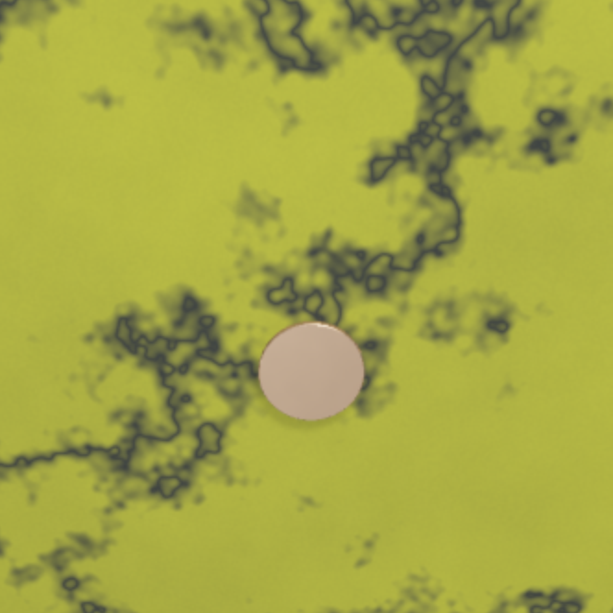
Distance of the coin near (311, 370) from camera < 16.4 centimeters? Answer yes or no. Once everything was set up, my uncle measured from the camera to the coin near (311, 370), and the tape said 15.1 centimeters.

yes

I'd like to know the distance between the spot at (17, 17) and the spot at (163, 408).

6.8 centimeters

